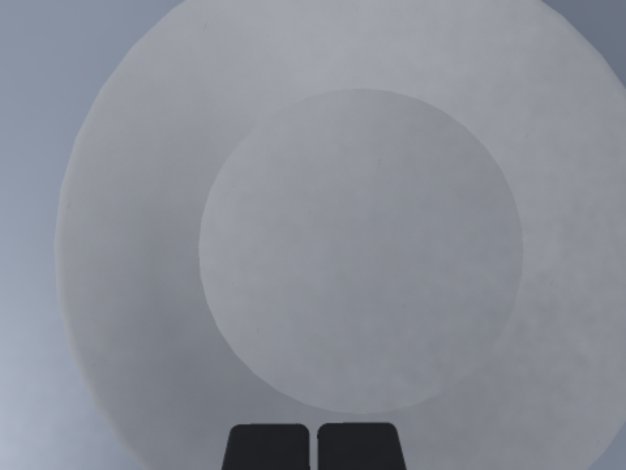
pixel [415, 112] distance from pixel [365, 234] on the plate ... 5 cm
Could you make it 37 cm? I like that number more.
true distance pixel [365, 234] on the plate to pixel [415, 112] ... 5 cm
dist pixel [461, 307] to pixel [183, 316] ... 9 cm
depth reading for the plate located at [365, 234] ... 24 cm
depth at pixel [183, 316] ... 24 cm
